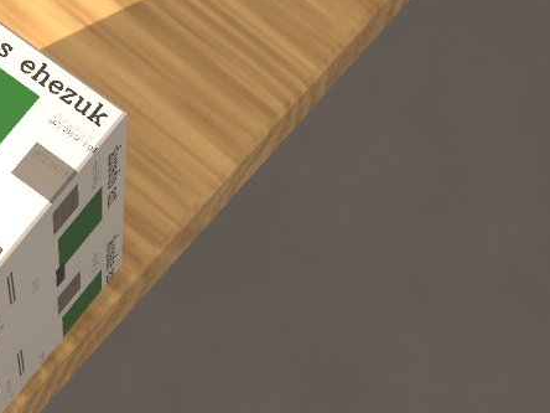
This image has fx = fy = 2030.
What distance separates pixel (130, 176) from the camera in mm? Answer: 582
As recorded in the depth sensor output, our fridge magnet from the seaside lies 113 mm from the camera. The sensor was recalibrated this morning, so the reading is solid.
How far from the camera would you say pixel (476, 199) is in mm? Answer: 1382
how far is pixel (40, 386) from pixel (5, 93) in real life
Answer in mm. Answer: 124
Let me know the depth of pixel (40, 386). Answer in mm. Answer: 561
